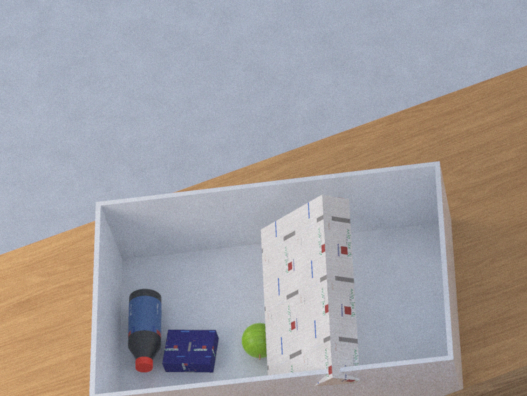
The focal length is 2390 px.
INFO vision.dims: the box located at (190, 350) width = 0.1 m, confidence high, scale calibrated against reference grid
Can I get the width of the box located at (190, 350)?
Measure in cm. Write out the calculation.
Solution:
Actual size ~ 10.0 cm (as stated)
So the width is 10.0 cm.
